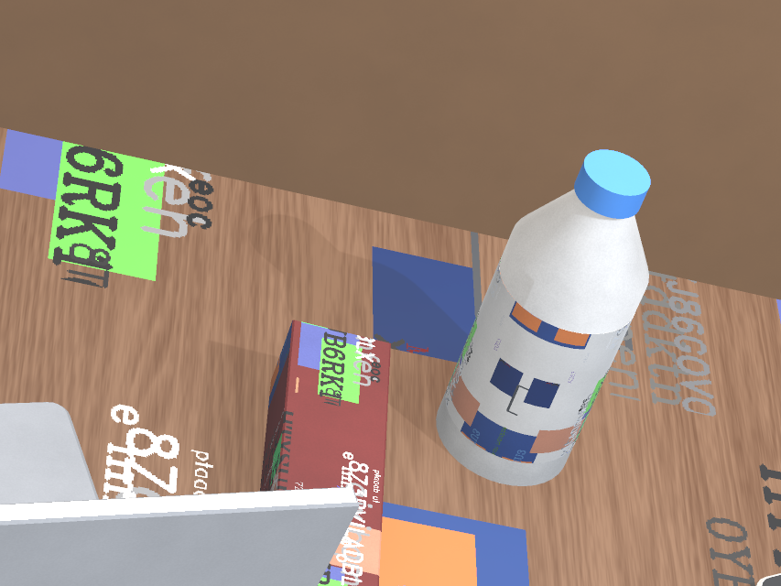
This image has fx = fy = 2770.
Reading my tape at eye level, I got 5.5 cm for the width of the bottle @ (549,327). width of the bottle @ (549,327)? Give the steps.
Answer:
Real size ≈ 5.5 cm, as given
There's nothing to calculate: the width is 5.5 cm.
